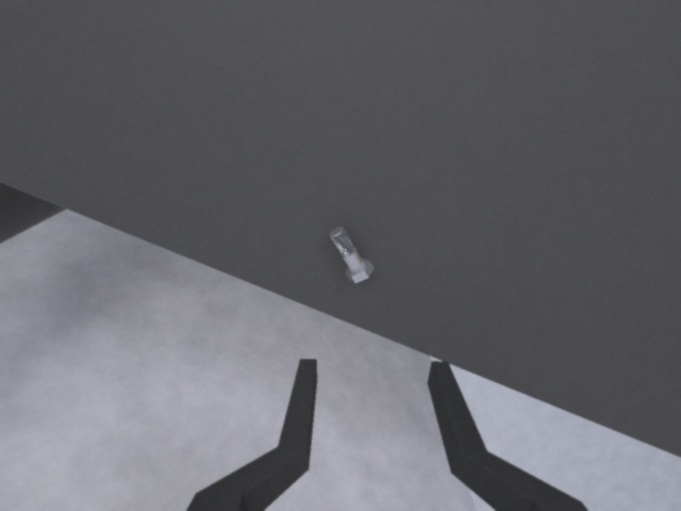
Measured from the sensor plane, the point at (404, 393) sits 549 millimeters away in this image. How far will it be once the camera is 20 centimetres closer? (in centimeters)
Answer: 34.9 centimetres
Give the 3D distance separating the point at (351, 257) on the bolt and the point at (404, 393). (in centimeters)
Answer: 49 centimetres
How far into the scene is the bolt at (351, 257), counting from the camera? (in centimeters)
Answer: 12.7 centimetres
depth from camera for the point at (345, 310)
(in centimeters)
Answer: 15 centimetres
